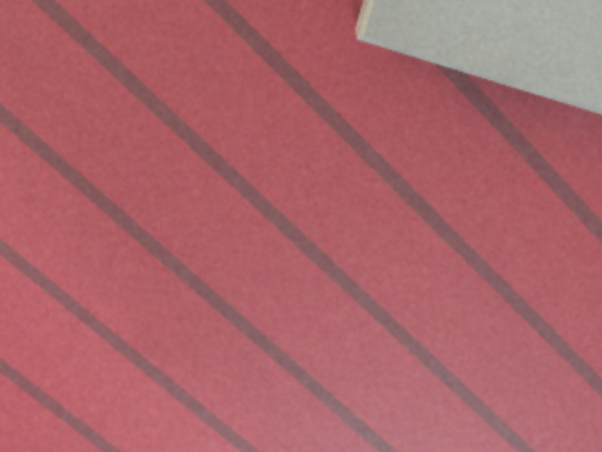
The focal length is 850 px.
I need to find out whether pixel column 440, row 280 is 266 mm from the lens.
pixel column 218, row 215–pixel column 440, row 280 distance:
55 mm
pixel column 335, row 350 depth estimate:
210 mm
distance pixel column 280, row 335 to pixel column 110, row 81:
72 mm
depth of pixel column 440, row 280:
203 mm
